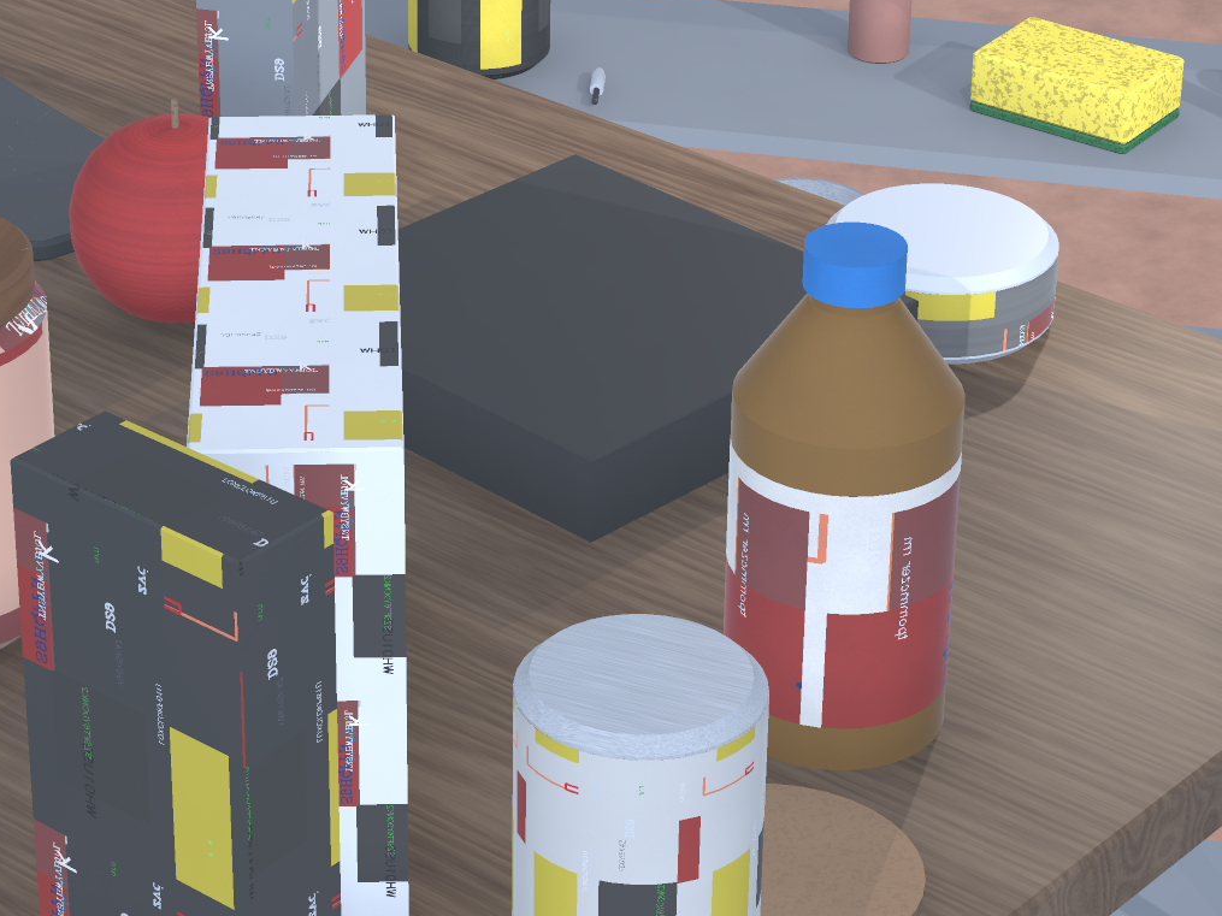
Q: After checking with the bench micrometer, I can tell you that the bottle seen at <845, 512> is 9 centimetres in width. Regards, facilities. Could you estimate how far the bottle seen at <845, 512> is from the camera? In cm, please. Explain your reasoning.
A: Real size = 9.0 cm (as stated)
Endpoints: (728, 489), (957, 502)
Size in the image = sqrt((957 - 728)^2 + (502 - 489)^2) = 229 px
Focal length: about 4030 px
Depth = focal length * real size / size in the image = 4030 * 9.0 / 229 = 158.4 cm
